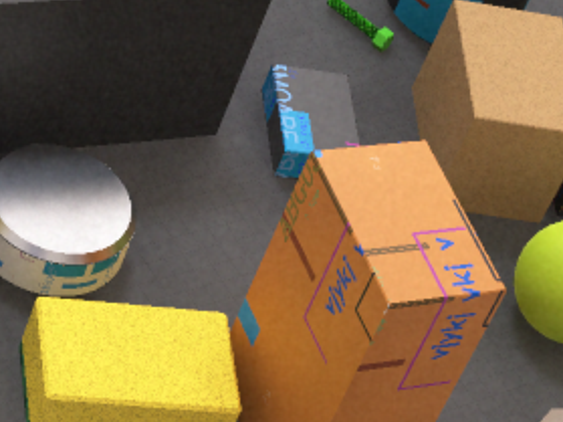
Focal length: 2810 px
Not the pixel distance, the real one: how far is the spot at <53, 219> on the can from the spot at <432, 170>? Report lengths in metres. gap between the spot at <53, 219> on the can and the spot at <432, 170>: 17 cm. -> 0.17m.
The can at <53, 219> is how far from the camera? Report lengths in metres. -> 1.16m.
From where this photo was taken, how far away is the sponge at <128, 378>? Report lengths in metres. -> 1.11m.
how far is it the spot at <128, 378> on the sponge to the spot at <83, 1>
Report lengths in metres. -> 0.16m.
